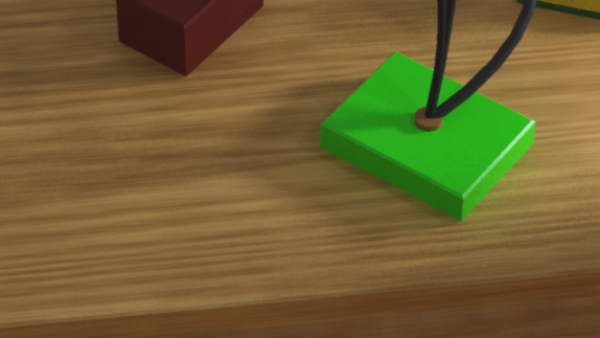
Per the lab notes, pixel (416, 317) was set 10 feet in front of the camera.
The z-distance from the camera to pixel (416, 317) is 10 feet.
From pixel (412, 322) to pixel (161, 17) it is 3 feet.
